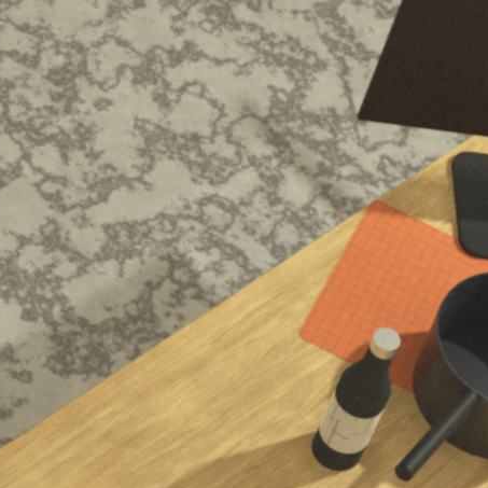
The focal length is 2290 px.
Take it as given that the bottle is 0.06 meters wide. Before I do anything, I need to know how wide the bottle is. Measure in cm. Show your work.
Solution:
Actual size = 6.0 cm (given)
So the width is 6.0 cm.
